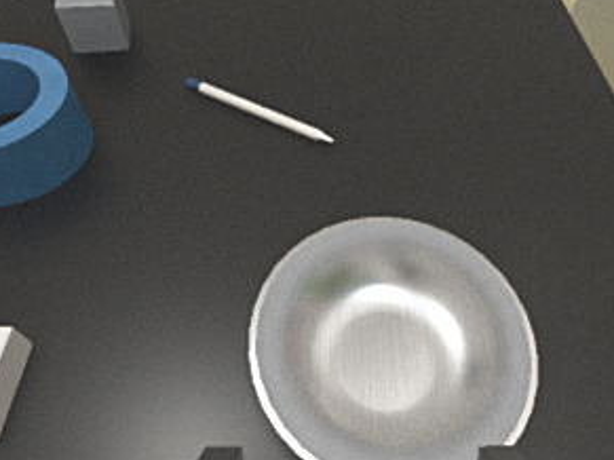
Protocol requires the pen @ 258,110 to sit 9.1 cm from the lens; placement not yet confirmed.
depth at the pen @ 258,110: 38.4 cm
